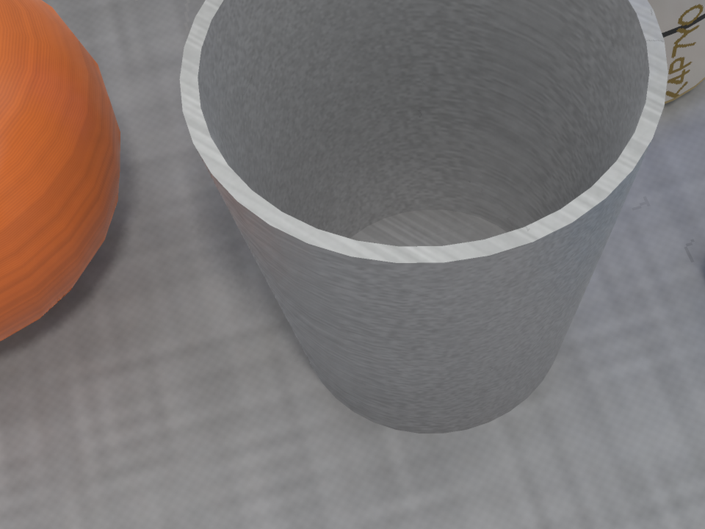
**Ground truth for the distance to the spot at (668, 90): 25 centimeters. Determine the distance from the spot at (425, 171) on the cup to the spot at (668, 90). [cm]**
About 5 centimeters.

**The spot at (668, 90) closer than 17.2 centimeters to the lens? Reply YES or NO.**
NO.

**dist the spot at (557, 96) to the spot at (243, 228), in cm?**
About 5.8 centimeters.

